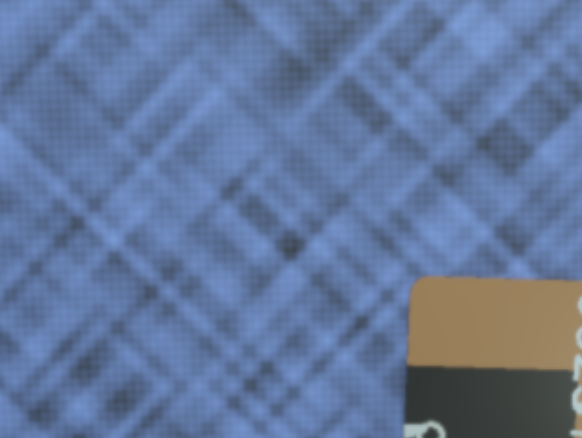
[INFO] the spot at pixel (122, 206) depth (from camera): 129mm
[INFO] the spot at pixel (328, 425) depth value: 128mm
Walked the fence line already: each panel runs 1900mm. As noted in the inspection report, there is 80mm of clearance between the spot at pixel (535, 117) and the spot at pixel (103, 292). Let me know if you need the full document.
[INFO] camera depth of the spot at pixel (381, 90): 130mm
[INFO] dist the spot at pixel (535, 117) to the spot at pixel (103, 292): 80mm
